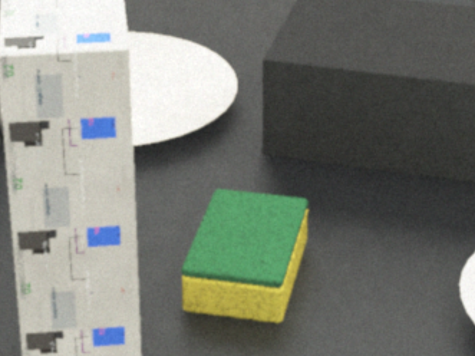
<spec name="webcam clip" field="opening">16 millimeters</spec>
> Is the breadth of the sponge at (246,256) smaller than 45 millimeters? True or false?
false
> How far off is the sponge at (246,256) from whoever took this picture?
926 millimeters
